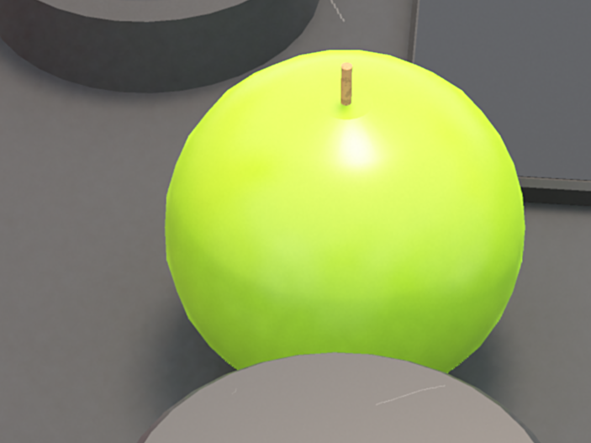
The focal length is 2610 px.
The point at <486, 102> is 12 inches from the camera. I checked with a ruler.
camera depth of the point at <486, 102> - 12 inches
